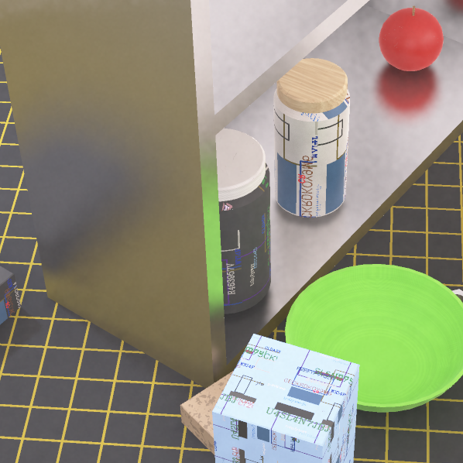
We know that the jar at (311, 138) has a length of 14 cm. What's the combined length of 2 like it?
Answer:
28 cm.
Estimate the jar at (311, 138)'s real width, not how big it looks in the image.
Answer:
Approximately 6 cm.
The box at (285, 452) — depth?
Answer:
Approximately 80 cm.
